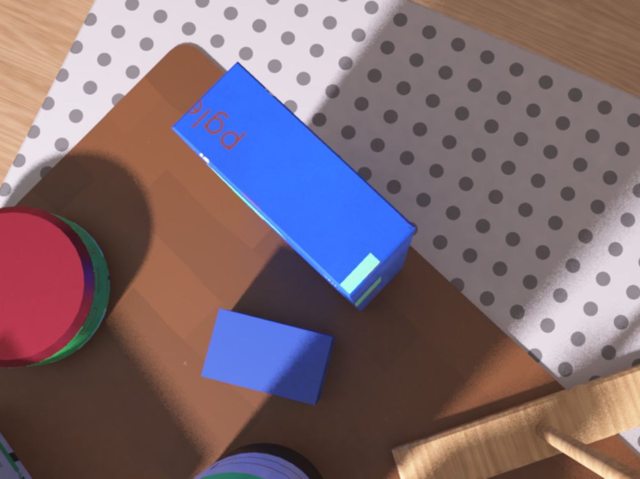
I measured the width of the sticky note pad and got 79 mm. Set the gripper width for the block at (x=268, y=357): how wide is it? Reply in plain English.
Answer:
The physical width of the block at (x=268, y=357) comes out to 36 mm.
